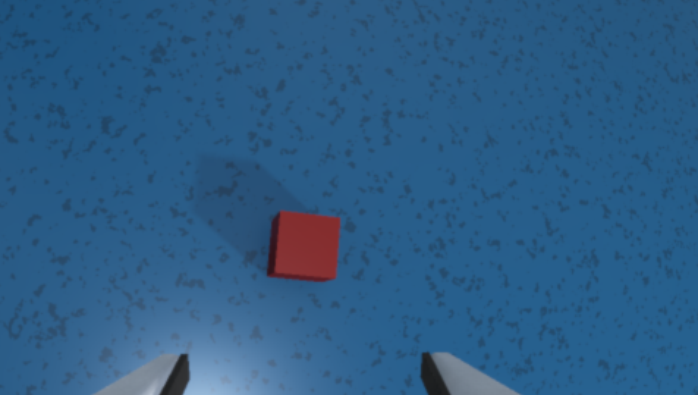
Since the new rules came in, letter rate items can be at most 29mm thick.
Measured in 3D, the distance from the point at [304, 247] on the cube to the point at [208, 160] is 68mm.
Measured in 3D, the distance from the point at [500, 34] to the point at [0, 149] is 292mm.
